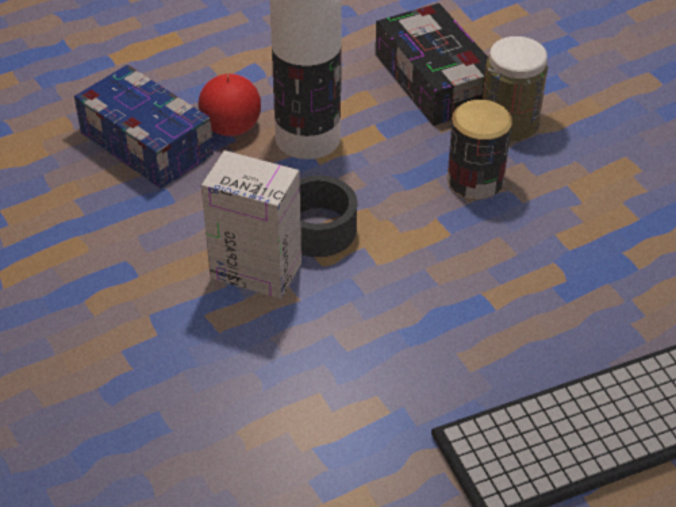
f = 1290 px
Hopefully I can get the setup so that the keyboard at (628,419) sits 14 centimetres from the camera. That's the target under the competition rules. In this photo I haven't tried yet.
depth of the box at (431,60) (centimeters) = 175
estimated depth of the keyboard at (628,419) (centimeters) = 139
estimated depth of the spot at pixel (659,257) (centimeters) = 158
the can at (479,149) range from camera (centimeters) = 159
